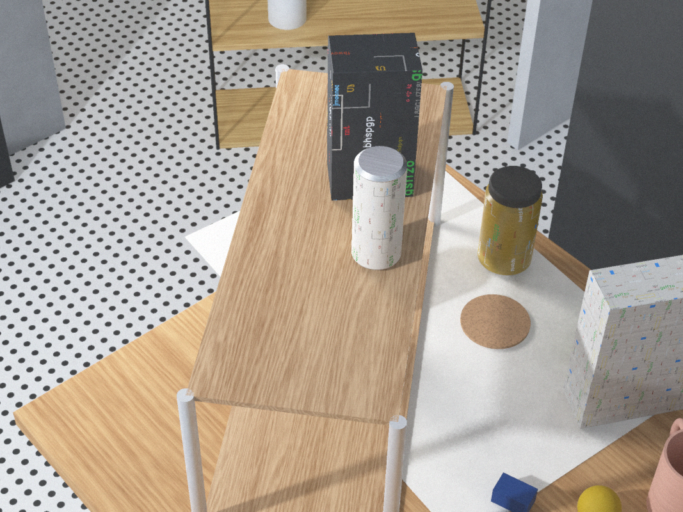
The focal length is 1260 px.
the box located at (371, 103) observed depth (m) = 1.31
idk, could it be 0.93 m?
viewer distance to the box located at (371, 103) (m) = 1.31
